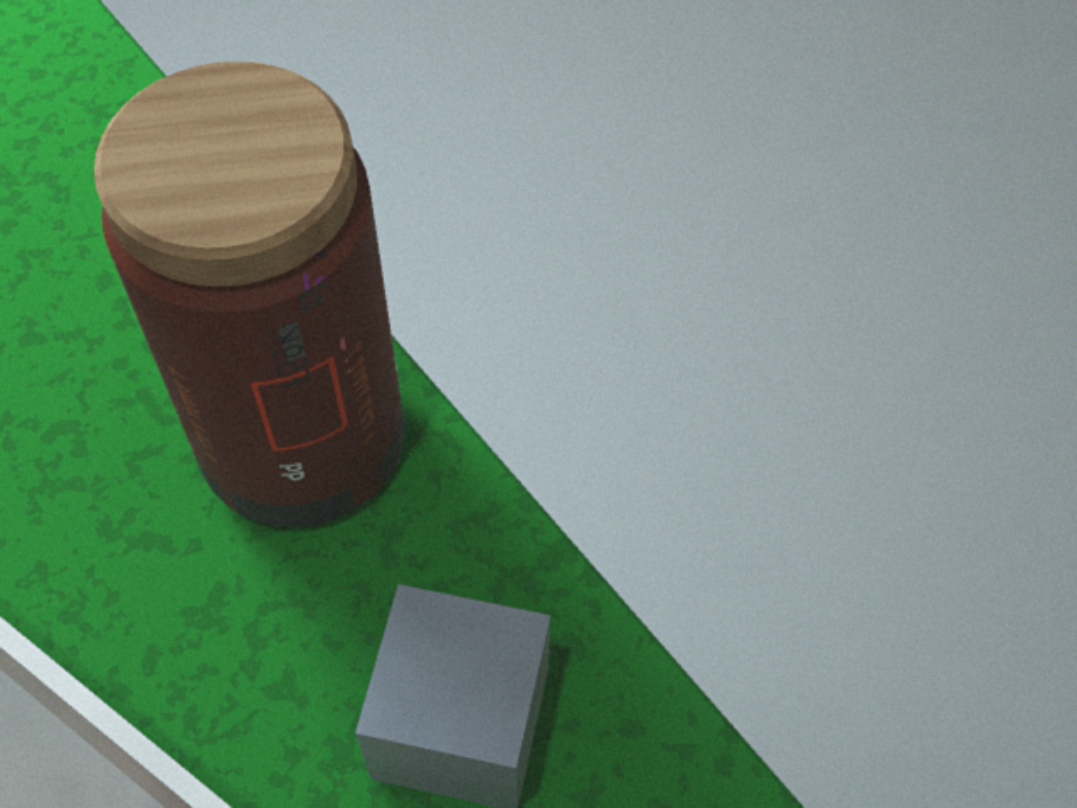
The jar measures 2.6 inches across.
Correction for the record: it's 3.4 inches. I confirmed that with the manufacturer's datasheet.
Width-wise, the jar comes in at 3.4 inches.
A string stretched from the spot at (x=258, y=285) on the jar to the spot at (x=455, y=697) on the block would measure 6.5 inches.
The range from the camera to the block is 20.2 inches.
